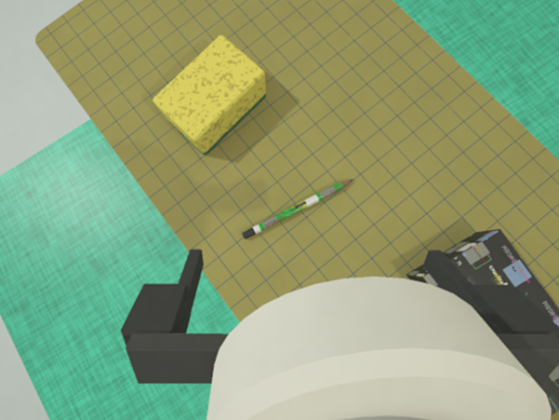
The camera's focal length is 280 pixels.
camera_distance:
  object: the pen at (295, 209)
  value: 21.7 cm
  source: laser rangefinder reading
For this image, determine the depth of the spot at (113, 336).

20.4 cm

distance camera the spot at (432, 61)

24.6 cm

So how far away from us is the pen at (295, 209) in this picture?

21.7 cm

